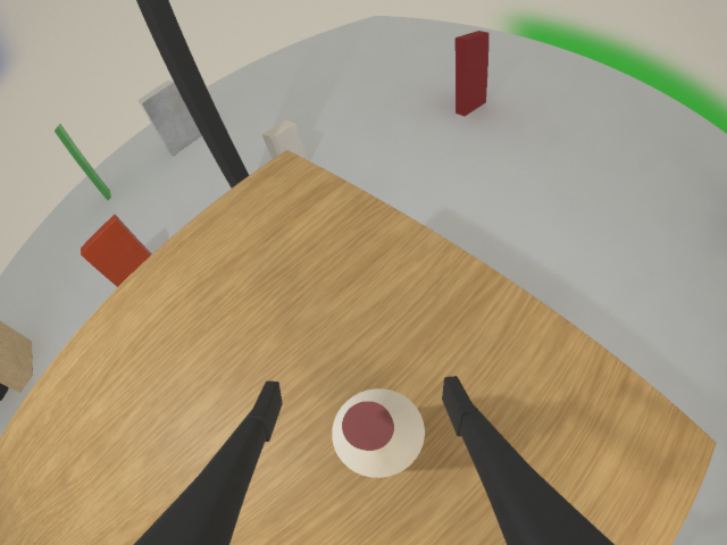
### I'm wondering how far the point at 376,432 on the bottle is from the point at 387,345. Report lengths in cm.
21.4

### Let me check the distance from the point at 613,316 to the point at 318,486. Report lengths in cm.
129.4

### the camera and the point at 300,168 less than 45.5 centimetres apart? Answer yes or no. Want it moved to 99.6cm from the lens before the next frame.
No.

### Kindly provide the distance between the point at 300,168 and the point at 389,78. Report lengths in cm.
238.9

